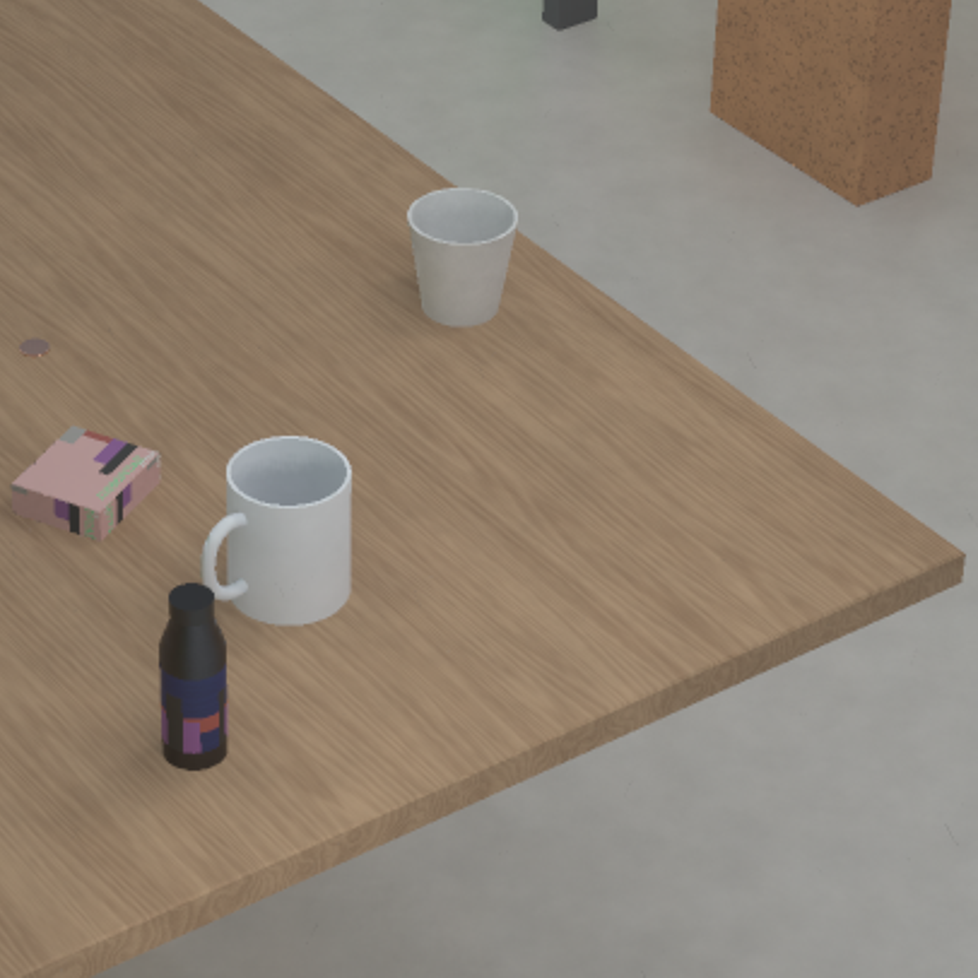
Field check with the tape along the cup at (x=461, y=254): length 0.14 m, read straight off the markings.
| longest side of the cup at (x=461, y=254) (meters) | 0.14 |
